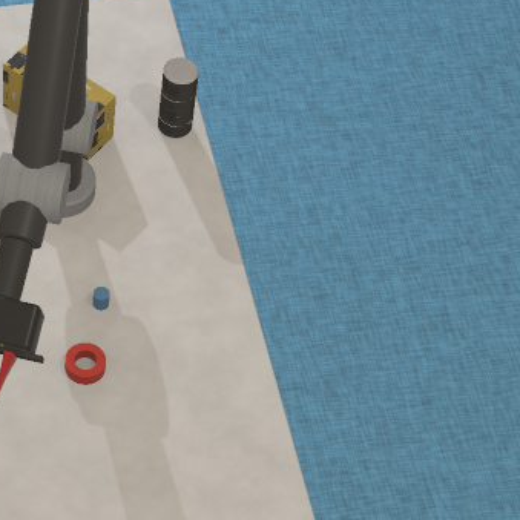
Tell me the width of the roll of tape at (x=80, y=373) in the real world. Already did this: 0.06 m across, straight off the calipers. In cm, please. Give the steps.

Physical span = 6.0 cm (given)
There's nothing to calculate: the width is 6.0 cm.
